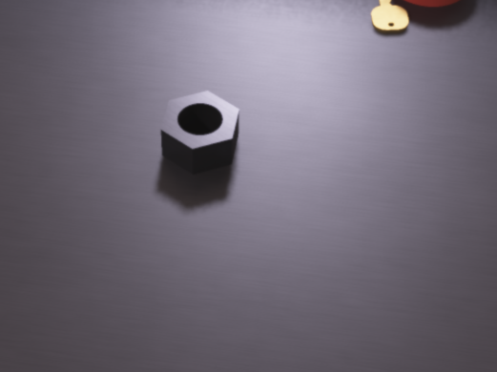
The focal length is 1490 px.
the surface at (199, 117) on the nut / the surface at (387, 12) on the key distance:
145 millimeters.
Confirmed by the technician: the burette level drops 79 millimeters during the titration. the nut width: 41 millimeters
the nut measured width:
41 millimeters.
